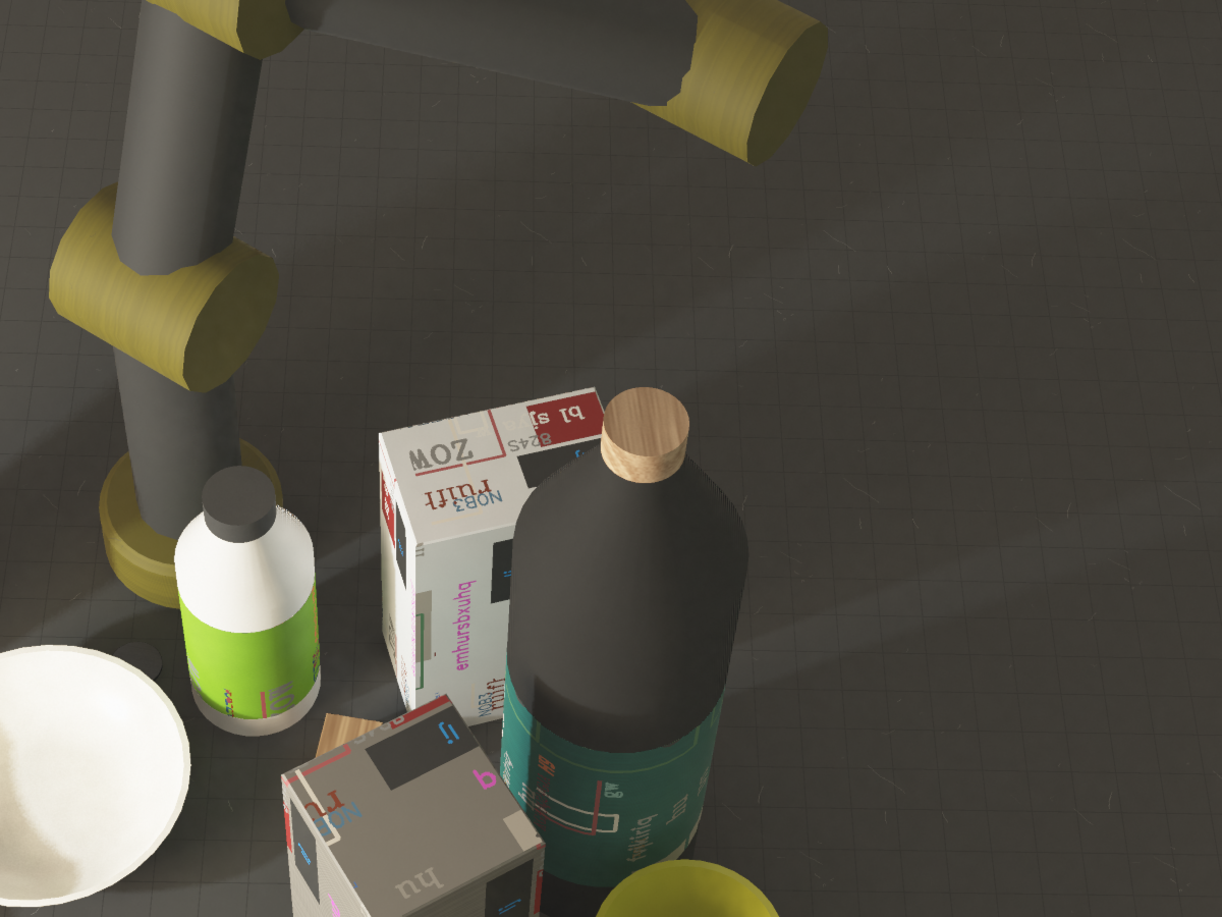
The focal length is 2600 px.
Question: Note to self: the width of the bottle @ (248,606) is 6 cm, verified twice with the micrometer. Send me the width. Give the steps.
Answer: Actual size = 6.0 cm (given)
No estimate is needed, so the answer is 6.0 cm.
